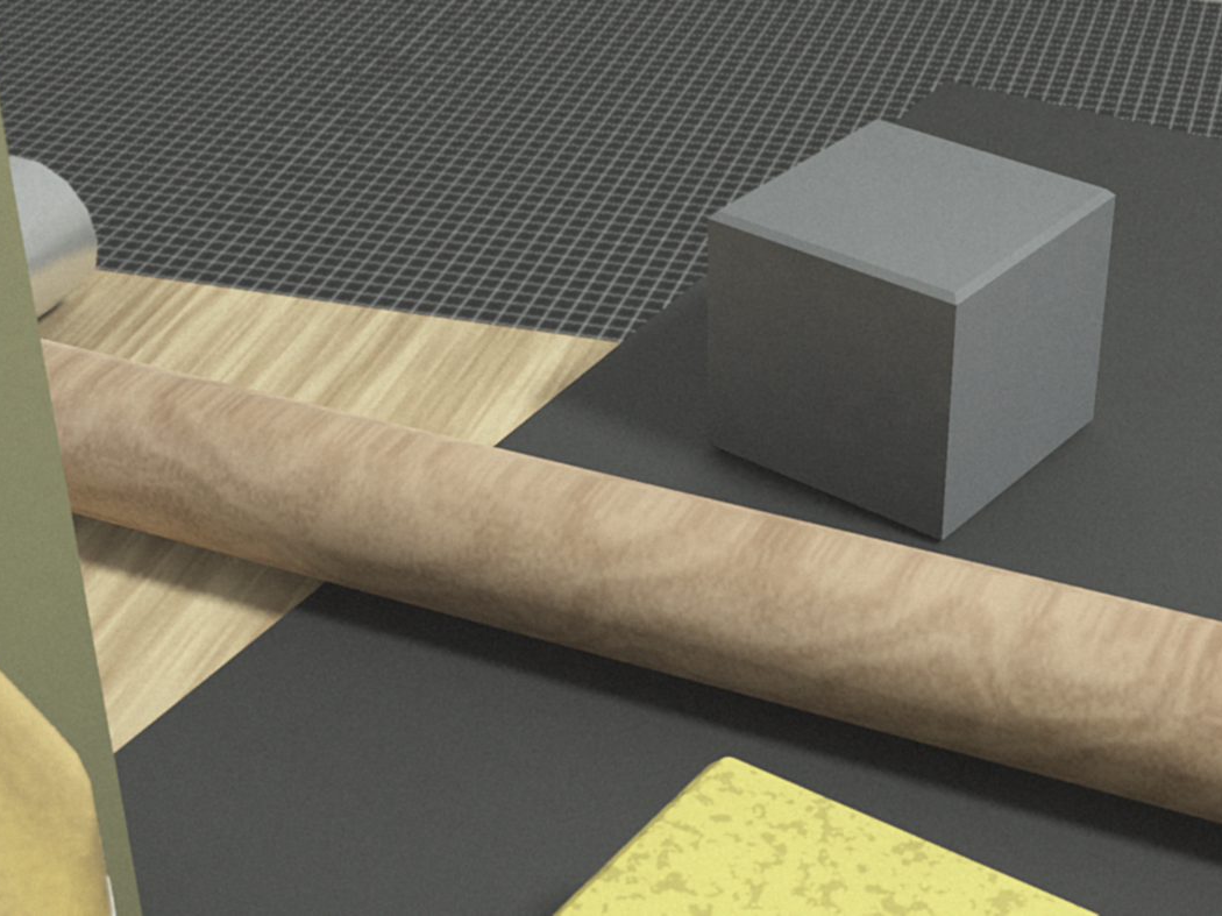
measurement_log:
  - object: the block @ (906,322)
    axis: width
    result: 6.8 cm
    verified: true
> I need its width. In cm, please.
6.8 cm
